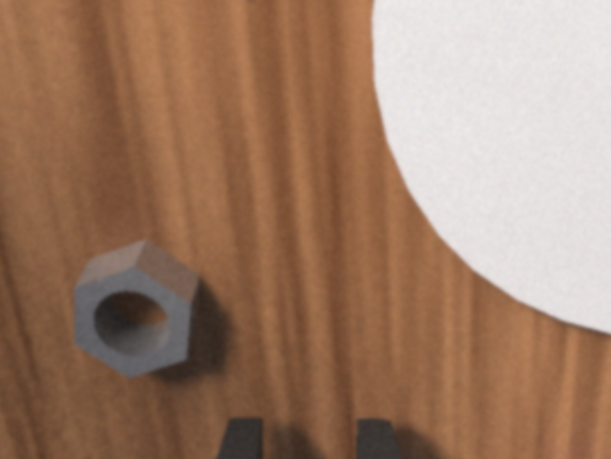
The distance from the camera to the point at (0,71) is 14.4 centimetres.
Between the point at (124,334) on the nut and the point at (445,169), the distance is 6.2 centimetres.
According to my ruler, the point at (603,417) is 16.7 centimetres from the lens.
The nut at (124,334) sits 15.9 centimetres from the camera.
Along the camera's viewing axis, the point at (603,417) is 16.7 centimetres out.
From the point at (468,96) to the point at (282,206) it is 3.5 centimetres.
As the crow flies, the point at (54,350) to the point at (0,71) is 5.2 centimetres.
